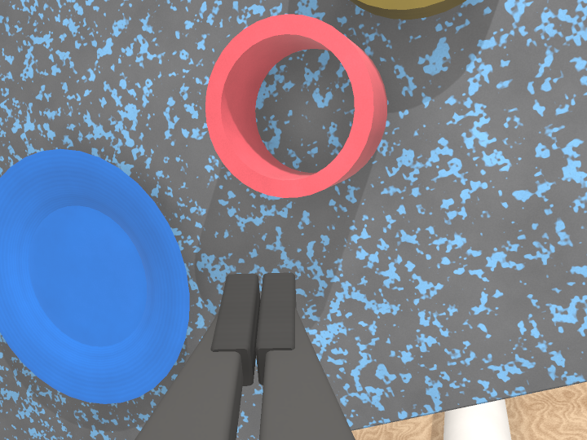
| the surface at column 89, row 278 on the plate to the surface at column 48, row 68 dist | 0.164 m. |
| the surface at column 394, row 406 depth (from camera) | 0.313 m. |
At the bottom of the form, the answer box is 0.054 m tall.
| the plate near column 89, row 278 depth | 0.375 m. |
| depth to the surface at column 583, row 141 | 0.25 m. |
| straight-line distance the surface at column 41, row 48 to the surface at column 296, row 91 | 0.206 m. |
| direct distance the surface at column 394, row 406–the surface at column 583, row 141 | 0.198 m. |
